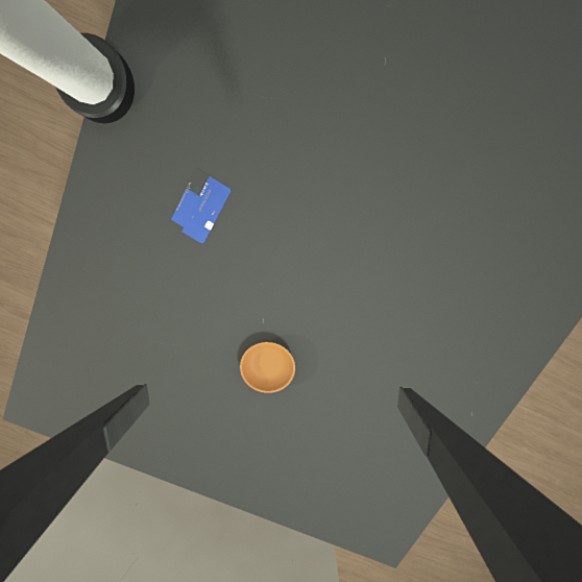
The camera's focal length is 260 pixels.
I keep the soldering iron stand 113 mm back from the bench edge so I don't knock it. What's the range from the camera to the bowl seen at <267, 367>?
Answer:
Roughly 410 mm.
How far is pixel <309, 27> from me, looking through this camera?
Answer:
Roughly 319 mm.
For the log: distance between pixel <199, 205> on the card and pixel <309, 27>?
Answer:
Roughly 257 mm.
